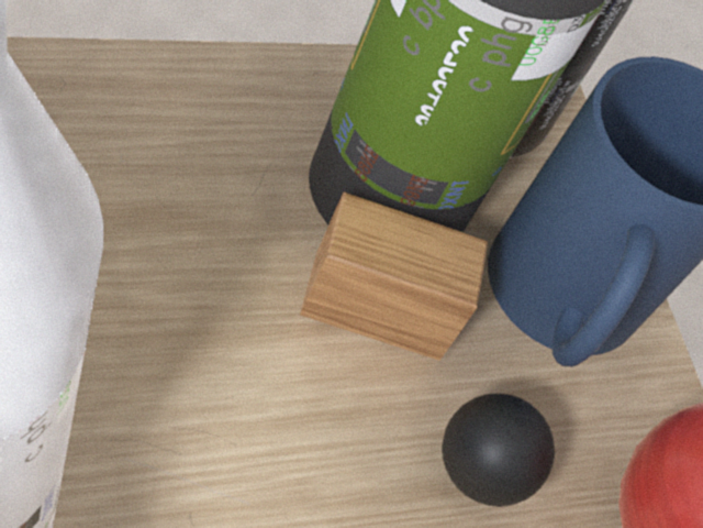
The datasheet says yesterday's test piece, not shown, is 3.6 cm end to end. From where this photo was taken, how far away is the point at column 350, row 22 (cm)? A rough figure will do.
158 cm.
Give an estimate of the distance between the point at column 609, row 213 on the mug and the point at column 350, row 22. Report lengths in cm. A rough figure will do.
118 cm.
